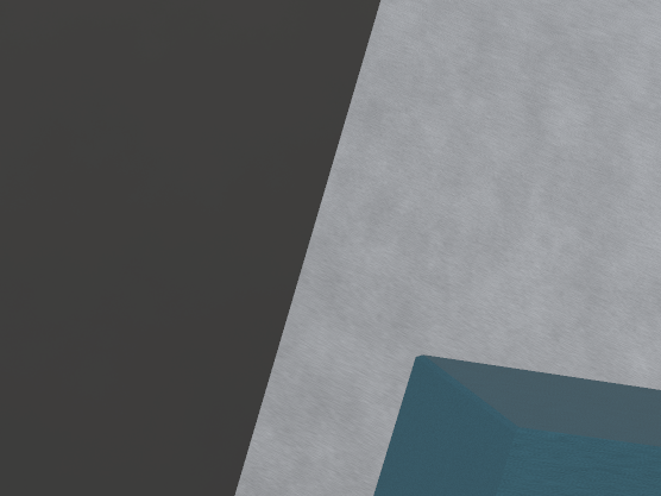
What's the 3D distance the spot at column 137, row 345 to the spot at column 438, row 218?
Approximately 2.25 m
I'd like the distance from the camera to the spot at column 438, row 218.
Approximately 3.56 m
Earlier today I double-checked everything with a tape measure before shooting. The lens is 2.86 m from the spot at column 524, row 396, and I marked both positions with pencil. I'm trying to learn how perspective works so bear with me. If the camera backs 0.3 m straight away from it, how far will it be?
3.16 m
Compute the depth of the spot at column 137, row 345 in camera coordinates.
Approximately 1.41 m
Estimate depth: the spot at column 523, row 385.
Approximately 2.9 m
